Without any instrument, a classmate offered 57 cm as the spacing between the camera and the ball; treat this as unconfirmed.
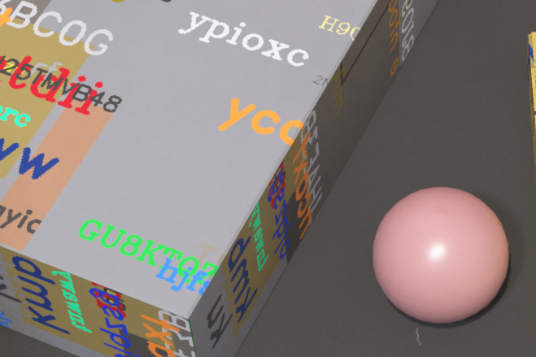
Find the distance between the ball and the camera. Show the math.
Real size ~ 3.9 cm
Opposite edges: (392, 303), (488, 207)
Apparent size = sqrt((488 - 392)**2 + (303 - 207)**2) = 136 px
Focal length ~ 1910 px
Distance = focal length * real size / apparent size = 1910 * 3.9 / 136 = 54.8 cm
